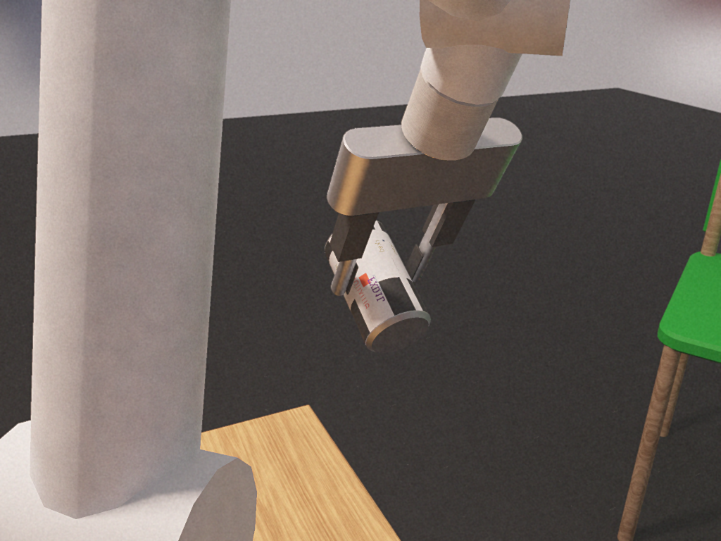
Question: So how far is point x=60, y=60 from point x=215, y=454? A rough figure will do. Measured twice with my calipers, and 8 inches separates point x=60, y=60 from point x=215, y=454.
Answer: The stated value is 8 inches.

